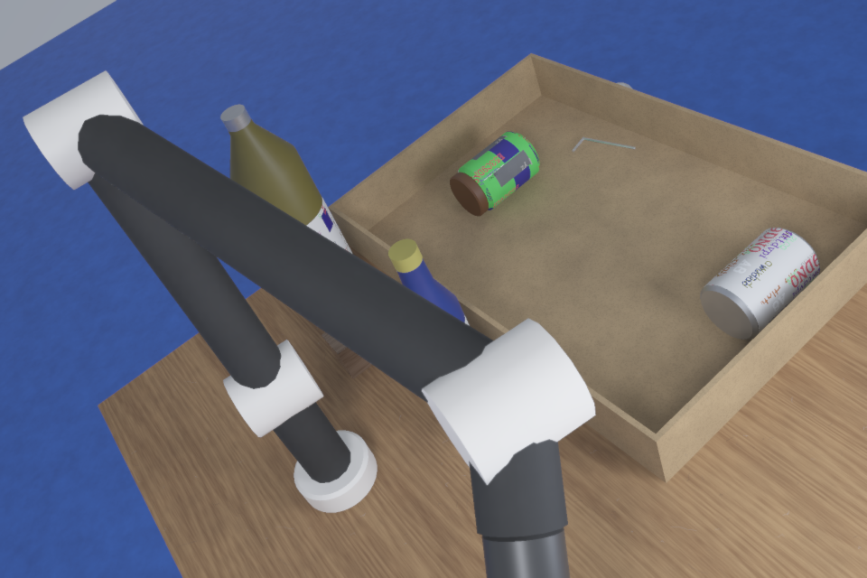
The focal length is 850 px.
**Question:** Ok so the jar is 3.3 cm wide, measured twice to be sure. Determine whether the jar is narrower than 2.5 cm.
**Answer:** no

